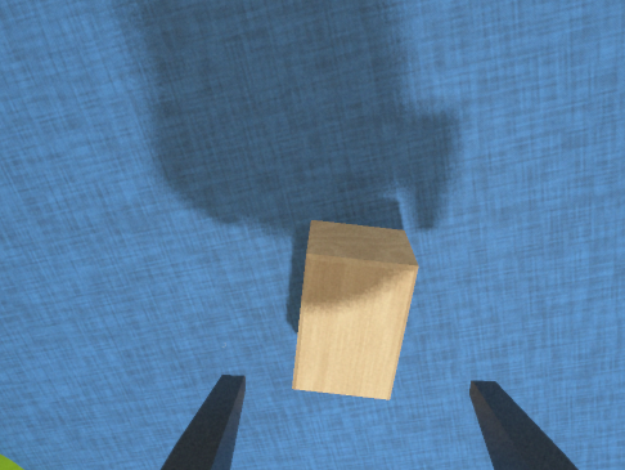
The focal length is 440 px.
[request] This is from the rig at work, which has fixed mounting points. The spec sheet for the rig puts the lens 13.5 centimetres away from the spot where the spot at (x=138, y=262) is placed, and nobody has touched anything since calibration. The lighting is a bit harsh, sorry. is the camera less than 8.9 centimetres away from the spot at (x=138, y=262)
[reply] No.
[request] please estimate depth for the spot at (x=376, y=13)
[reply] About 10.6 centimetres.
